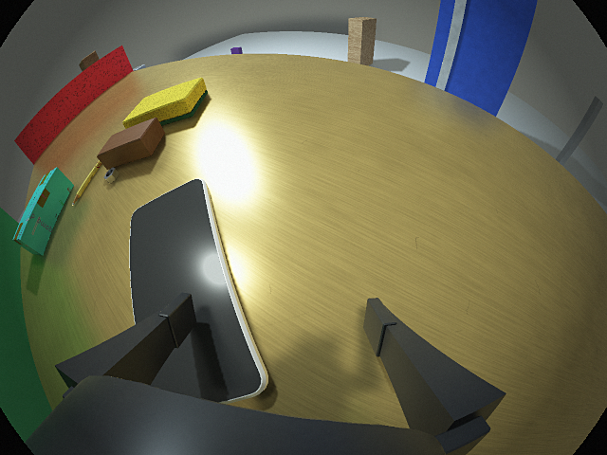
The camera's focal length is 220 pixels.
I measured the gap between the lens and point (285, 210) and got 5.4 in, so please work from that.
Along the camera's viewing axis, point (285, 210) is 5.4 in out.
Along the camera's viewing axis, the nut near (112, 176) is 6.7 in out.
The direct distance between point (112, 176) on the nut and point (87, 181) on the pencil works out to 2.8 in.
